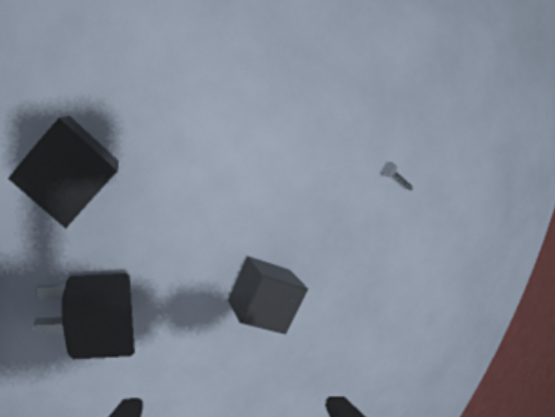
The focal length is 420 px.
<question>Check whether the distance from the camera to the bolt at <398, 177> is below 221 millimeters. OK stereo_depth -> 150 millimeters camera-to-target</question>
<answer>Yes</answer>
